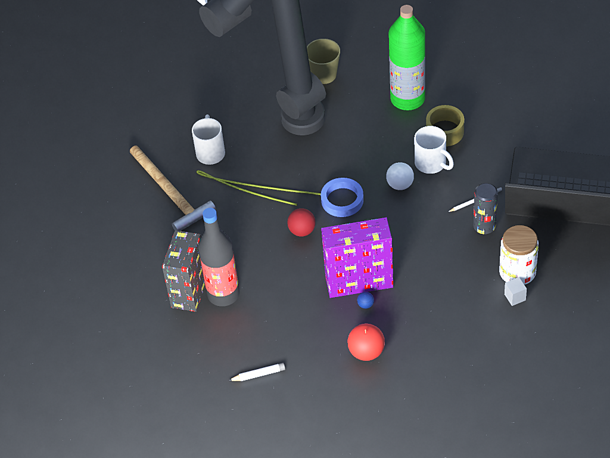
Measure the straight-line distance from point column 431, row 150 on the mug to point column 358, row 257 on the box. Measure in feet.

I'd say 1.3ft.

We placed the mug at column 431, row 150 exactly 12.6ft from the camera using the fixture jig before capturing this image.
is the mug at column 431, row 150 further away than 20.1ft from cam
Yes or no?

No.

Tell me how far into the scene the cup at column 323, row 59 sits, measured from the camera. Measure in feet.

The depth is 13.5ft.

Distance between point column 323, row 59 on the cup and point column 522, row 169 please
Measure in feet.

It comes to 2ft.

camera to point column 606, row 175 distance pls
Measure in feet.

12.7ft.

